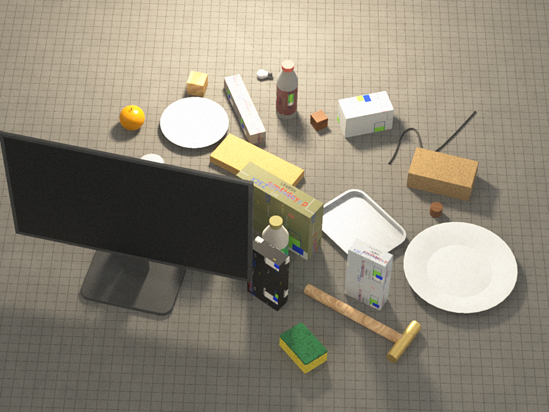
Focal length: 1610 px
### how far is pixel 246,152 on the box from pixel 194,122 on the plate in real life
Roughly 18 centimeters.

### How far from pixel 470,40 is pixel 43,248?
Roughly 128 centimeters.

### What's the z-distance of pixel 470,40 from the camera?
Roughly 426 centimeters.

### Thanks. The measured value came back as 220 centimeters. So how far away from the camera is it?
220 centimeters.

